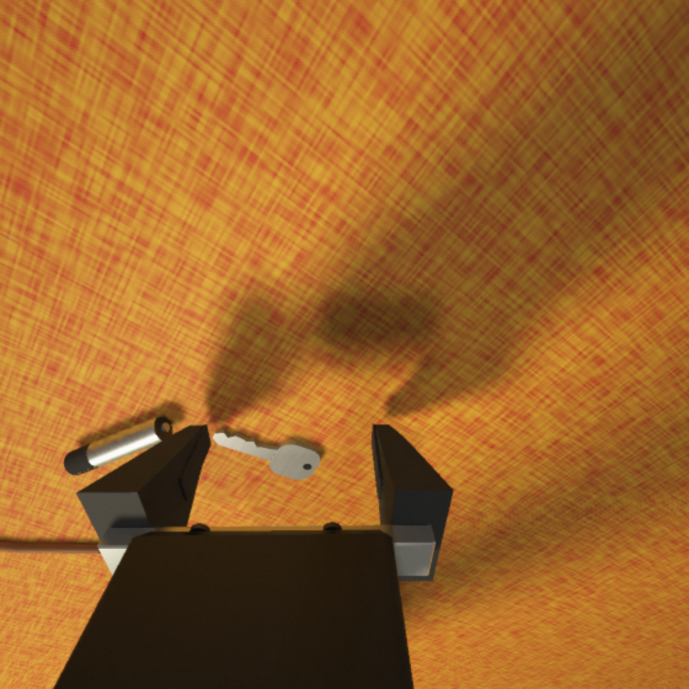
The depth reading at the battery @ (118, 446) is 0.14 m.
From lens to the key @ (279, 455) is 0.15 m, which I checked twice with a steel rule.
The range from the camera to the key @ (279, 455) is 0.15 m.
